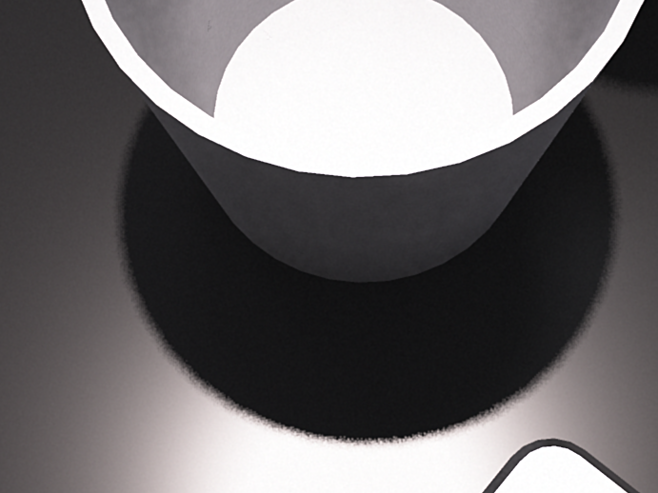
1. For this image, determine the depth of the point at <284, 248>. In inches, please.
14
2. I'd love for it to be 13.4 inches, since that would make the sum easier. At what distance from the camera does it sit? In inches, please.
14
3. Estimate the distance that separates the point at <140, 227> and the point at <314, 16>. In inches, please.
2.1
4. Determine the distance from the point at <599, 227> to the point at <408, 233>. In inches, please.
2.3
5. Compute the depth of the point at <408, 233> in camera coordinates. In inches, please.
13
